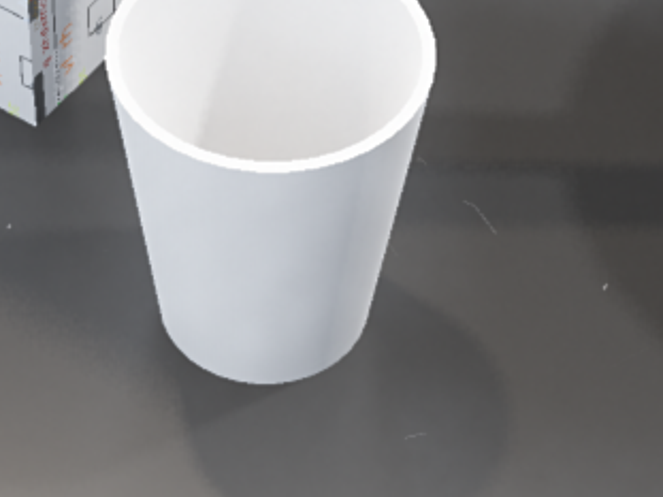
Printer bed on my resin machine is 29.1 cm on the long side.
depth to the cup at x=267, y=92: 75.8 cm
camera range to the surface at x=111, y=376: 75.7 cm
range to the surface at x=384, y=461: 74.1 cm
